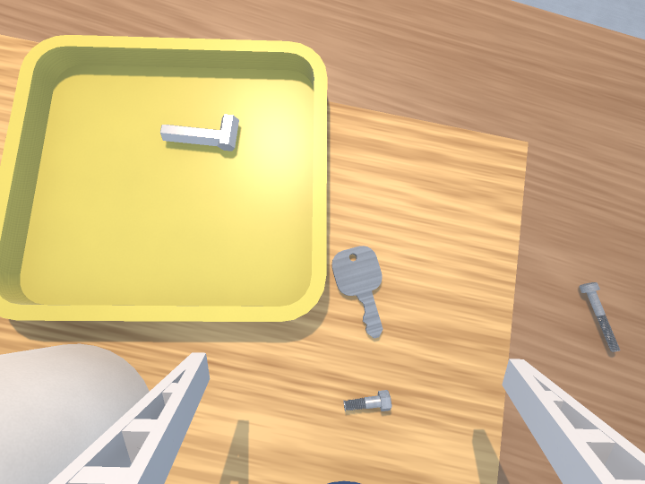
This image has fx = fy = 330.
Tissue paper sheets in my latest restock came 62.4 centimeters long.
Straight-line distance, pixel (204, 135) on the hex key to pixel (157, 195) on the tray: 3.9 centimeters.
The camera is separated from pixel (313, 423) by 15.3 centimeters.
